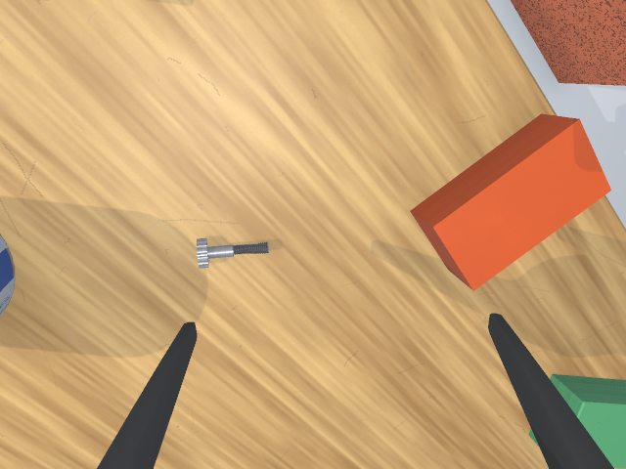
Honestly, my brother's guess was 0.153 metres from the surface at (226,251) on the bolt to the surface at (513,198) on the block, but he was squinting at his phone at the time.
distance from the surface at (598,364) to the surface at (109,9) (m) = 0.346
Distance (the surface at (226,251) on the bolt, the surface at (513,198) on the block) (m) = 0.141
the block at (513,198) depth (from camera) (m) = 0.243
